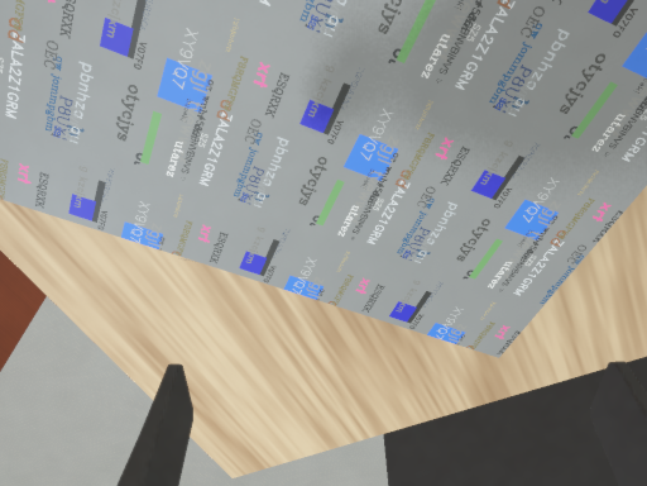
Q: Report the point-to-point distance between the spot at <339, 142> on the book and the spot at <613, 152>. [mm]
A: 93 millimeters
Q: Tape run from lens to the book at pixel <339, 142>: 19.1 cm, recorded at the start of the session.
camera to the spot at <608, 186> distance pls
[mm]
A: 200 millimeters
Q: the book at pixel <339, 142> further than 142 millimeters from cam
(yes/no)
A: yes
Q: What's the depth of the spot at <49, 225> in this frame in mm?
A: 242 millimeters
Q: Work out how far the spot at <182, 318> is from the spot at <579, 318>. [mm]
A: 190 millimeters
